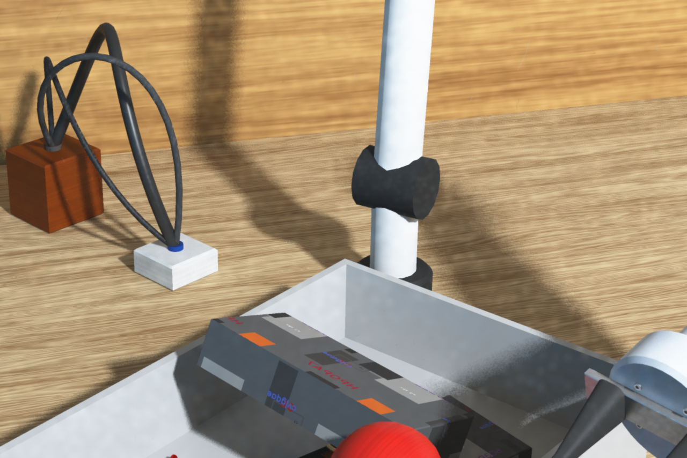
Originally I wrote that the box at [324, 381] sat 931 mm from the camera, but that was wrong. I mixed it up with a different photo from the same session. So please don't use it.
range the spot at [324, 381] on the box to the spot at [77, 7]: 713 mm
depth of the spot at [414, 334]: 1287 mm
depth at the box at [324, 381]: 1066 mm
